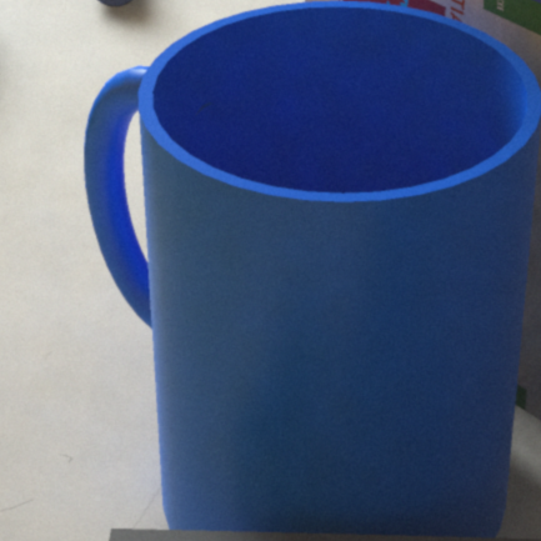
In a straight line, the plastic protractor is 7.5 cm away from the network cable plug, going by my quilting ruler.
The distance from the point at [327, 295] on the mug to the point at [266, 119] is 7.9 cm.
